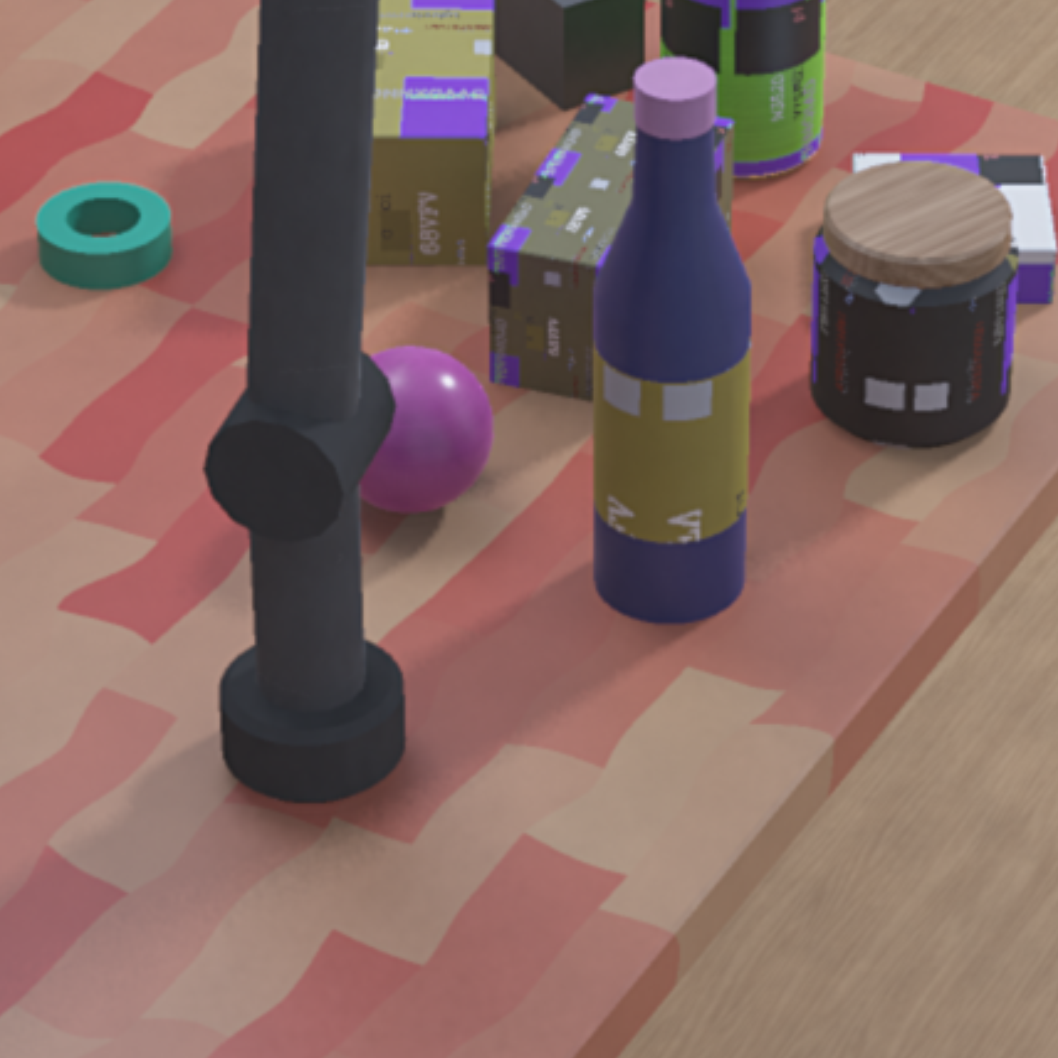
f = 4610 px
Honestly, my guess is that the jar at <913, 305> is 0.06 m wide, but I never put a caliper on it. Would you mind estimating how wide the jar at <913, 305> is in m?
about 0.08 m
